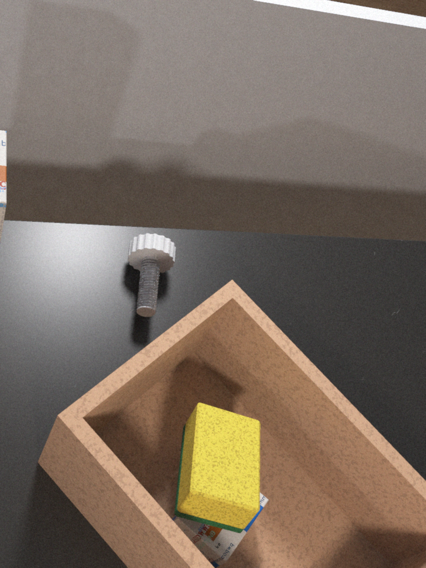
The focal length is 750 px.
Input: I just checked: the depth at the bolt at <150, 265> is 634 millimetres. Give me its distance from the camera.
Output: 634 millimetres
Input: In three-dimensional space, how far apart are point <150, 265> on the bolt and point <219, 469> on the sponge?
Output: 196 millimetres
